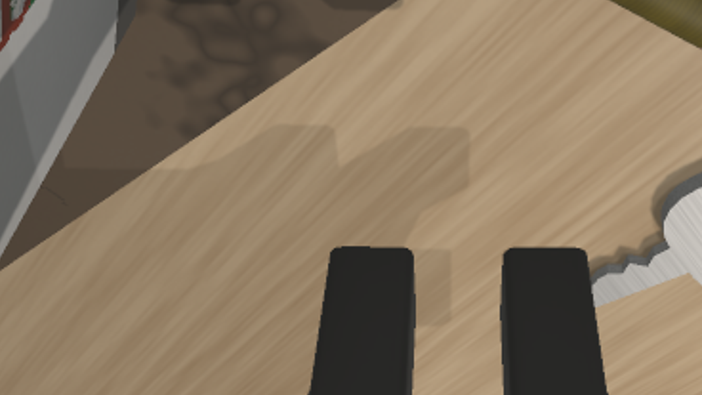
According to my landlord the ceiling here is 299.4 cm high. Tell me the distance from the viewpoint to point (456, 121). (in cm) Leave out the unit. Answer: 12.3
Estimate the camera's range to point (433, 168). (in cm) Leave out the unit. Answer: 13
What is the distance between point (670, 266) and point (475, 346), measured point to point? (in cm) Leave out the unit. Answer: 3.9
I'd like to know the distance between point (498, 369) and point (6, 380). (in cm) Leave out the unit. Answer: 9.5
